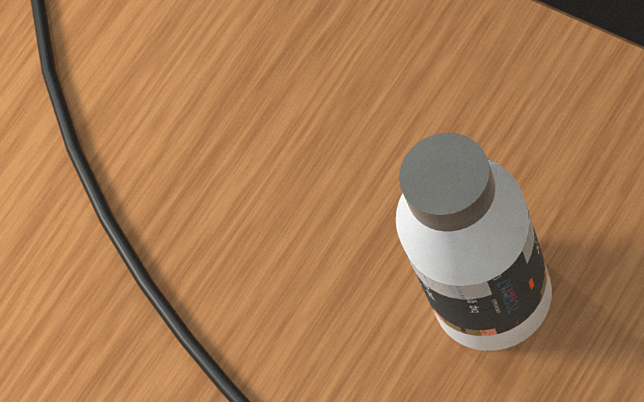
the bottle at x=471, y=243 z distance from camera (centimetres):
65
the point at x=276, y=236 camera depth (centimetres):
77
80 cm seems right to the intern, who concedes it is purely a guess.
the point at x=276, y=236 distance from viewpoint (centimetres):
77
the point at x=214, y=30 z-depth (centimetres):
81
